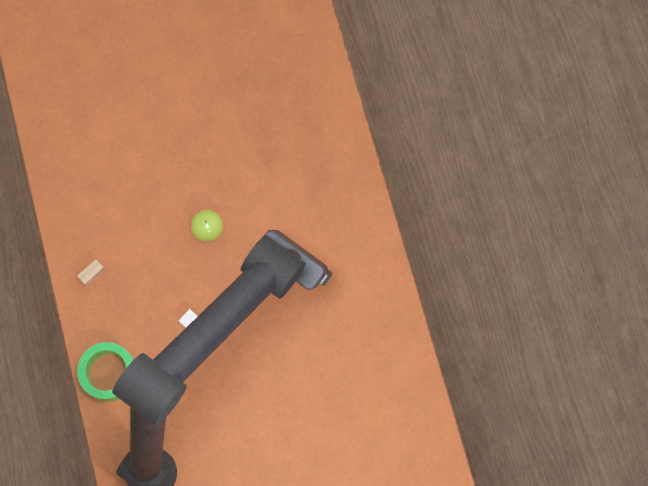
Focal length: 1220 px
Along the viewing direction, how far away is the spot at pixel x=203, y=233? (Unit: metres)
2.34 meters
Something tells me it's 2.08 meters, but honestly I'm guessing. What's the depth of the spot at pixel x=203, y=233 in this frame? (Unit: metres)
2.34 meters
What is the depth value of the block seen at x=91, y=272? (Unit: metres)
2.34 meters
